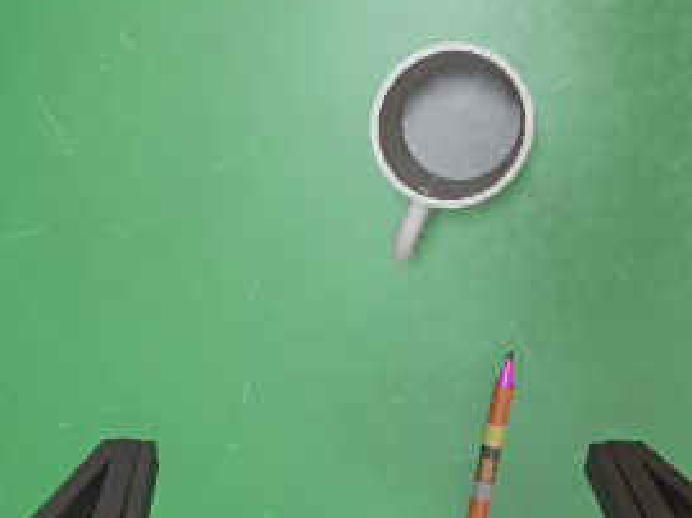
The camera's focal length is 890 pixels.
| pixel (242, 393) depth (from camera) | 53 cm. |
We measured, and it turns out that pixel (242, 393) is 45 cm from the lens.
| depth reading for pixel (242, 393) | 45 cm. |
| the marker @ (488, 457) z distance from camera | 42 cm. |
